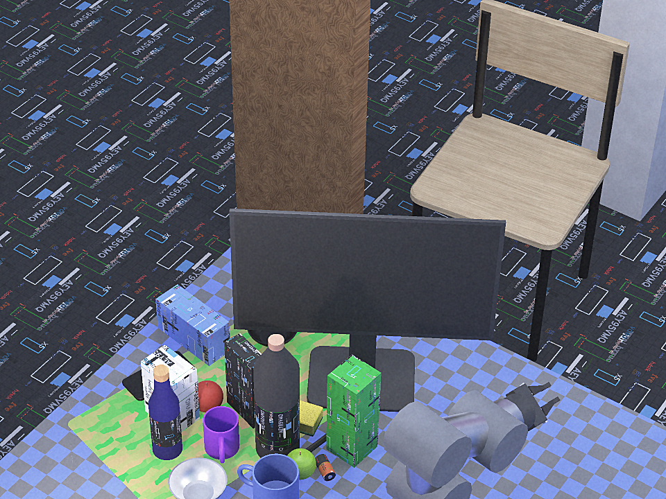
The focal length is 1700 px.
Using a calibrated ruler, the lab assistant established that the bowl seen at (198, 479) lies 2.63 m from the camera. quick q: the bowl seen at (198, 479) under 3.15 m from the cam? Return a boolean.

true

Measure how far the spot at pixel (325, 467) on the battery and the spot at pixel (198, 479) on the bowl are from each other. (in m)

0.2 m

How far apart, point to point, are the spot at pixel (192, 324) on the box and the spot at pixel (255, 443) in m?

I get 0.24 m.

